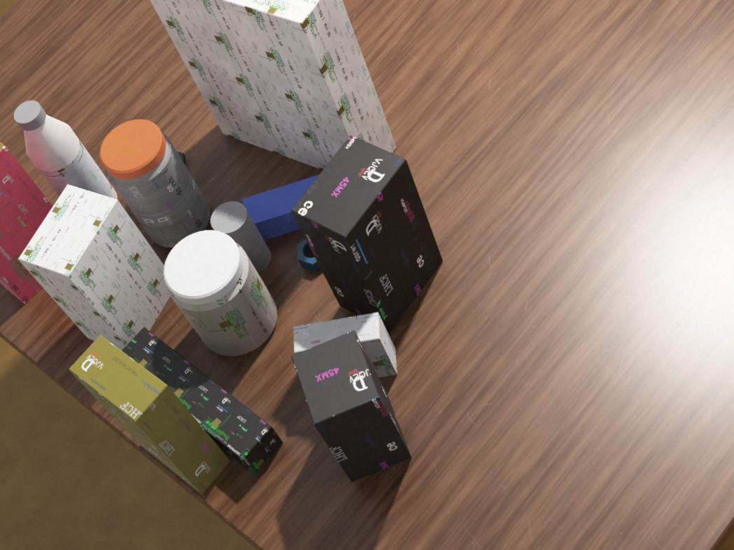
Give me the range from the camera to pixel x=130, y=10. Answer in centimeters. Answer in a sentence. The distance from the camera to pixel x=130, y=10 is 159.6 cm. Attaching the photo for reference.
Pixel x=130, y=10 has a depth from the camera of 159.6 cm.
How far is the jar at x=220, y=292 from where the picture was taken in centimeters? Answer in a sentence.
Measured from the camera, the jar at x=220, y=292 is 119.3 cm away.
